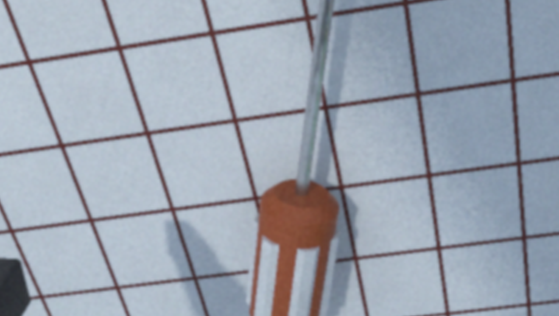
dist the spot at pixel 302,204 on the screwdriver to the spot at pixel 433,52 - 4.8 cm.
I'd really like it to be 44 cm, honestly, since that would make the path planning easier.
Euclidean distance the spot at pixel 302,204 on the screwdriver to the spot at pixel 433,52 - 4.8 cm.
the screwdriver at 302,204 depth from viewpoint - 17.7 cm.
